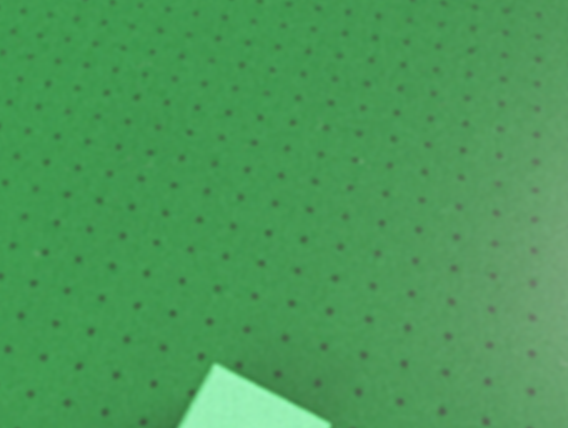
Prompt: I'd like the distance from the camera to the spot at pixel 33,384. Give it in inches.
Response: about 7.6 inches

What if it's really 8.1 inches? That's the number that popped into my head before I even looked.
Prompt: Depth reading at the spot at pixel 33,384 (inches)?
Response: about 7.6 inches

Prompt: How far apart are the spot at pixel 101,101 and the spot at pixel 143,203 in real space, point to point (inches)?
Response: about 1.8 inches

